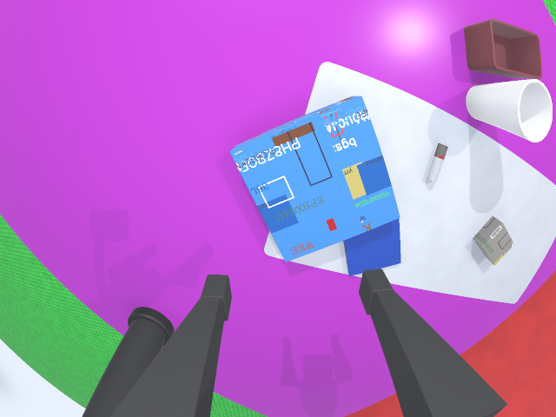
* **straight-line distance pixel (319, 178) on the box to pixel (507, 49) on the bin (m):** 0.347
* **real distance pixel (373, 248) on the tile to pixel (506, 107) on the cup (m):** 0.247
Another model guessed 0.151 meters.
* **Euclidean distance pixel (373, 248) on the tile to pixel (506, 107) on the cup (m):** 0.247
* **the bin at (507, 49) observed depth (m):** 0.242
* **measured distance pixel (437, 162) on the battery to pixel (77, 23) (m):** 0.527
